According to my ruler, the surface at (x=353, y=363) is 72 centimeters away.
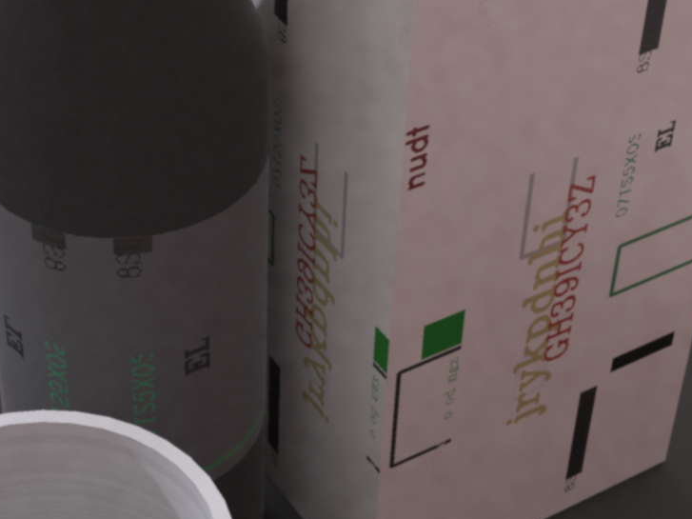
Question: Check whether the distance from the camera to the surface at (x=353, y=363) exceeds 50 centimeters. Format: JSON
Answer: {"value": true}

